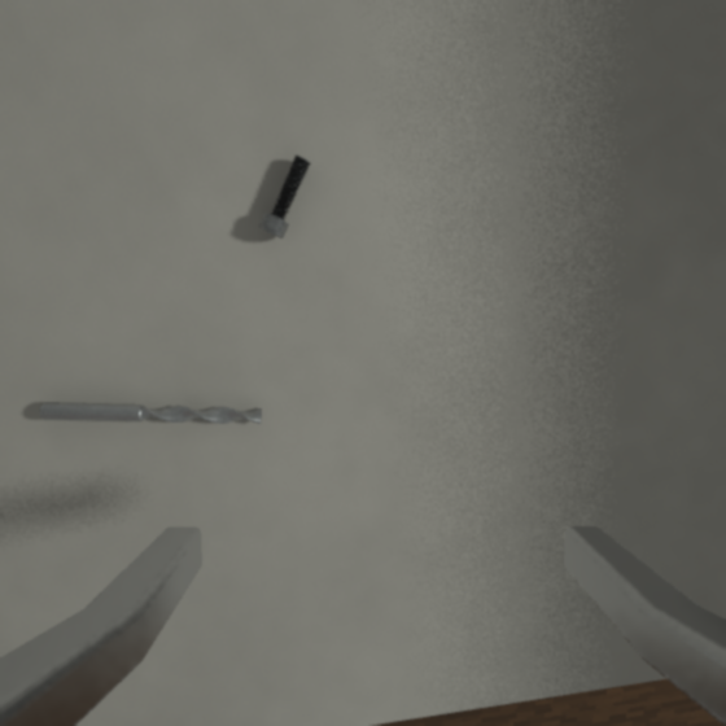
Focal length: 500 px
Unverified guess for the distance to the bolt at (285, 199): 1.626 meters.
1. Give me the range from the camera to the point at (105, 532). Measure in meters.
That's 0.194 meters.
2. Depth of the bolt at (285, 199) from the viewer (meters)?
It's 0.169 meters away.
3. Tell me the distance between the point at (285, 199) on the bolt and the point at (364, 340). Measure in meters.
Close to 0.057 meters.
